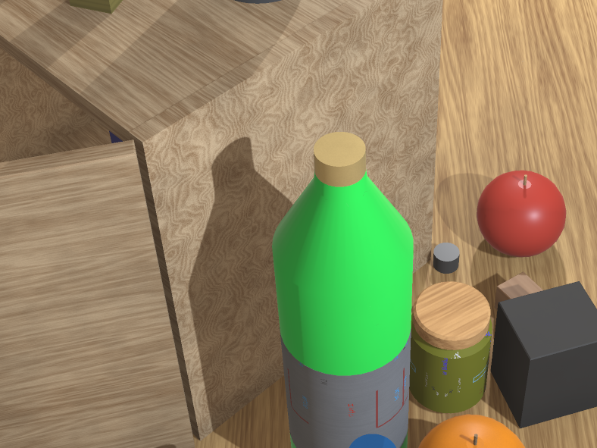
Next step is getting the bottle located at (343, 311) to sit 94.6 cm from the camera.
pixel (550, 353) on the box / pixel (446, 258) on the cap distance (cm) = 18.5
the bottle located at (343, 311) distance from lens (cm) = 68.8
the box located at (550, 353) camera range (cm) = 82.2
